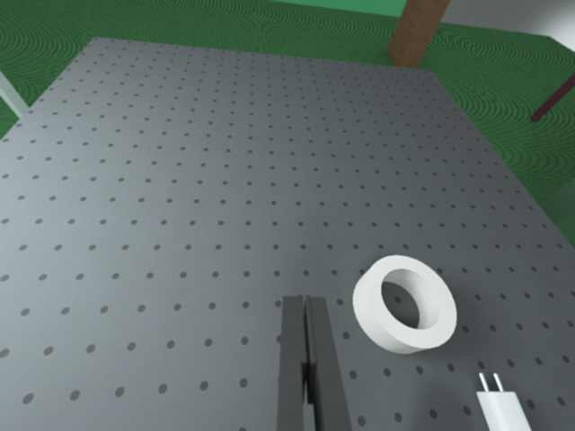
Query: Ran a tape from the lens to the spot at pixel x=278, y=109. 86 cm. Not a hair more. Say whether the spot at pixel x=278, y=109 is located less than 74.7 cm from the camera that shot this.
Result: no
